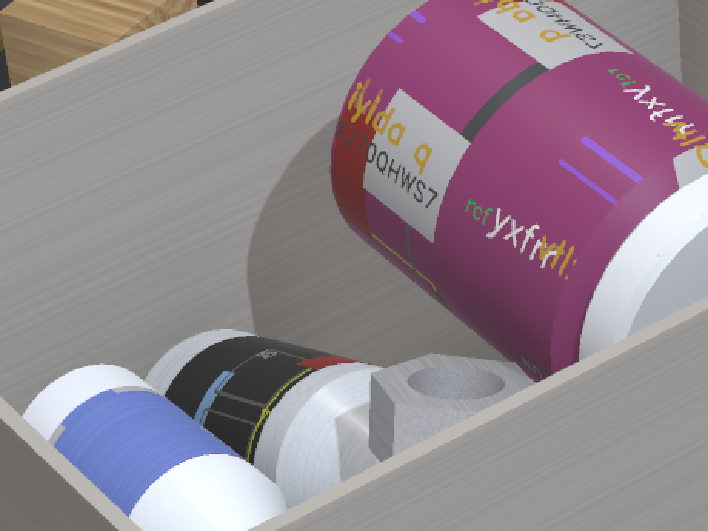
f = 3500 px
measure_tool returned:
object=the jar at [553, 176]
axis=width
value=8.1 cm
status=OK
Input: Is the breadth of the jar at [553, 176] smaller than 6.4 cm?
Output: no
